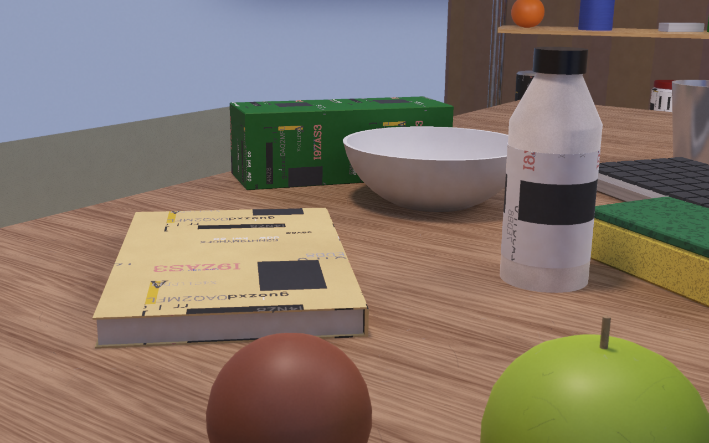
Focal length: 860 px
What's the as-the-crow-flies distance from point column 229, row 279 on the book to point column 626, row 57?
~435.1 centimeters

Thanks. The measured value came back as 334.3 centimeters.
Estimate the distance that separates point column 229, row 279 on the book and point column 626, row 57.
It comes to 334.3 centimeters.

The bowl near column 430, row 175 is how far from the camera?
It's 47.8 centimeters away.

